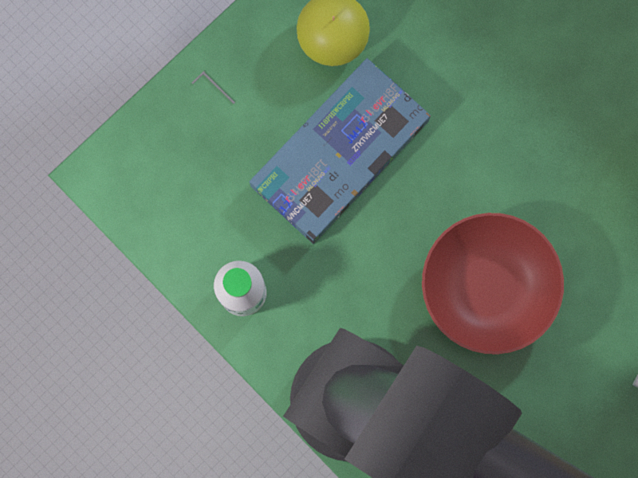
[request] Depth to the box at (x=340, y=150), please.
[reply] roughly 1.57 meters
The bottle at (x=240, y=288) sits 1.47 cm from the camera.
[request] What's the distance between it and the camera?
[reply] Roughly 1.47 meters. The 1.47 cm figure must have the wrong number or unit.
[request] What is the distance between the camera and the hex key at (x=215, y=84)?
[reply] roughly 1.61 meters
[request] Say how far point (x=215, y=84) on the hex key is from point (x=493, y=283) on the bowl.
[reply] roughly 0.39 meters
